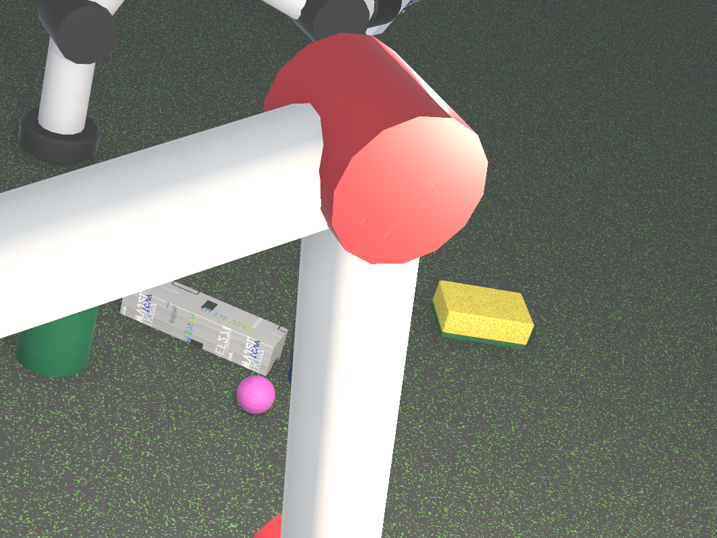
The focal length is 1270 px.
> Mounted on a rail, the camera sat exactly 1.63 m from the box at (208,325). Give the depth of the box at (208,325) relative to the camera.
1.63 m
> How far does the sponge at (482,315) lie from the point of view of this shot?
1.82 m
